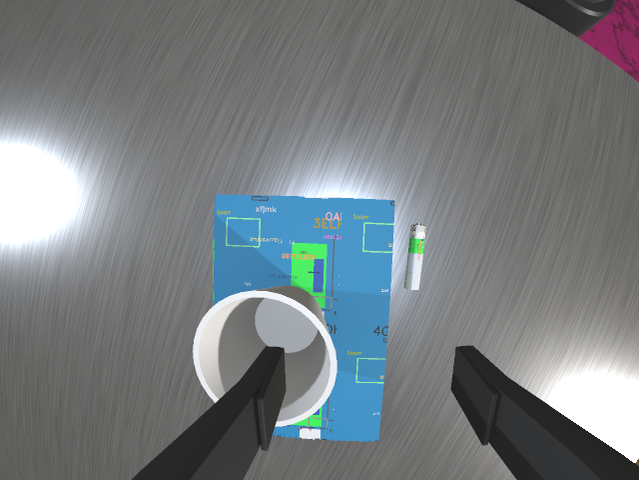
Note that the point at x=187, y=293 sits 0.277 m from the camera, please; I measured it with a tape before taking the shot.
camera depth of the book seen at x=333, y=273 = 0.25 m.
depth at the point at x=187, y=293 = 0.277 m.
